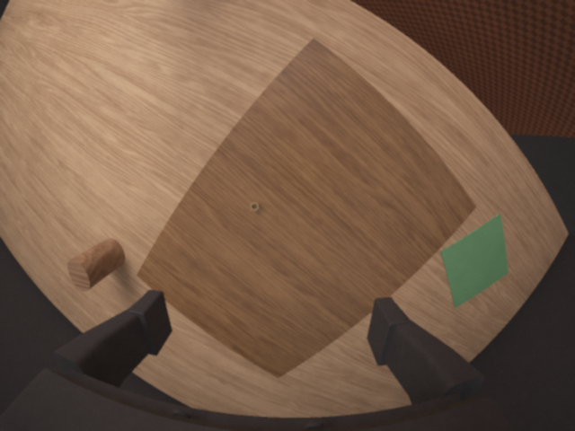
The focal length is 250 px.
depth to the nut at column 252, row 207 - 285mm.
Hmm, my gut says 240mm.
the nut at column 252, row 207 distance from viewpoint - 285mm.
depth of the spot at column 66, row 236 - 333mm.
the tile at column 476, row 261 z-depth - 281mm.
